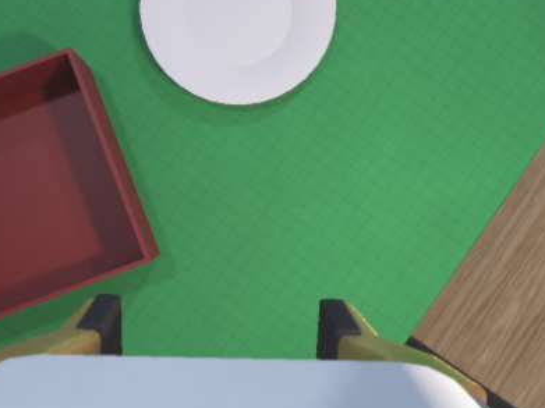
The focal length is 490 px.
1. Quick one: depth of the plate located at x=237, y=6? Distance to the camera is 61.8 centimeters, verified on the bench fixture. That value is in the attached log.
61.8 centimeters
